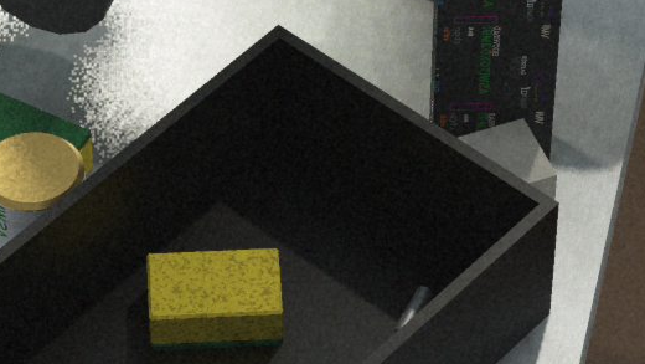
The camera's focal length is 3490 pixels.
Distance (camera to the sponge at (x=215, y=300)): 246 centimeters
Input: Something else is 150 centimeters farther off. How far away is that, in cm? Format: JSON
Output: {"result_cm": 396}
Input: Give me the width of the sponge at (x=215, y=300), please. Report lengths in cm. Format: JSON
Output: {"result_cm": 9}
